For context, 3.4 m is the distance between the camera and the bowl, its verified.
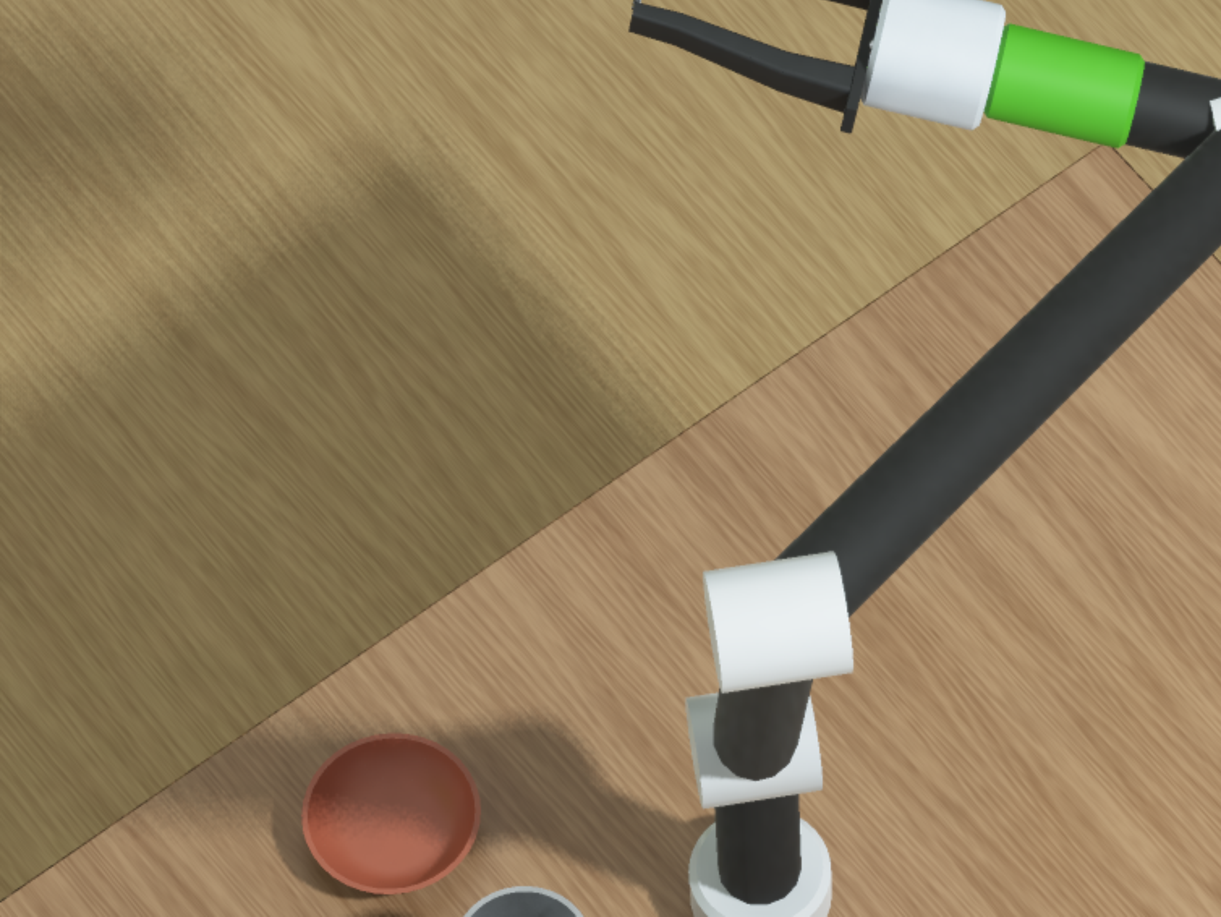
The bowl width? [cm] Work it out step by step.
Distance = 340.0 cm (as stated)
Opposite edges: (302, 813), (480, 813)
Apparent size = 480 - 302 = 178 px
Focal length ~ 8250 px
Actual size = distance * apparent size / focal length = 340.0 * 178 / 8250 = 7.3 cm
